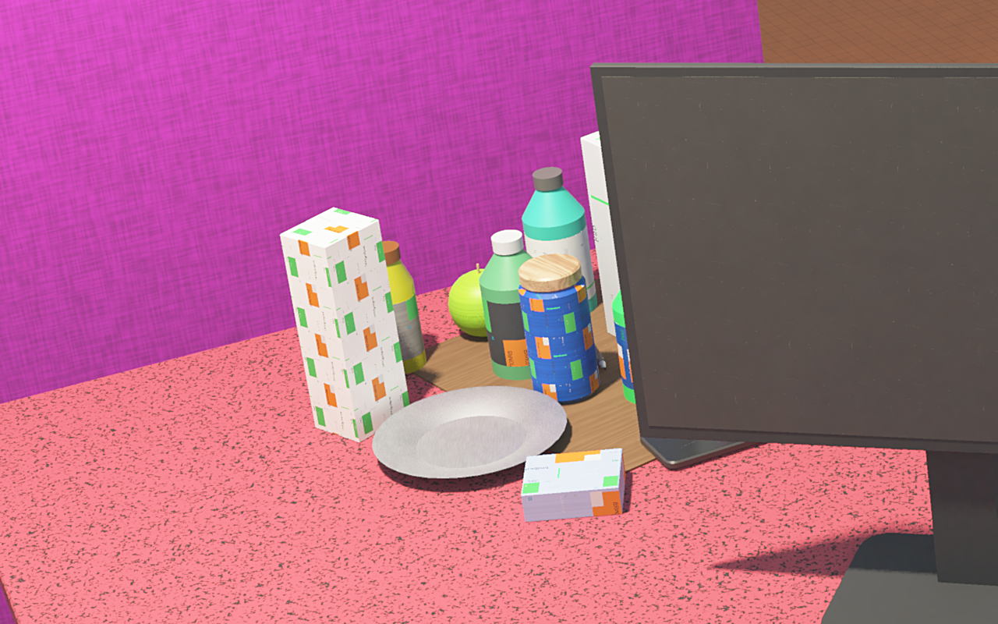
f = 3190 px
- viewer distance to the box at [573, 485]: 2.86 meters
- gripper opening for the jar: 0.06 meters
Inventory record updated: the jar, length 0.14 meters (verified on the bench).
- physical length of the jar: 0.14 meters
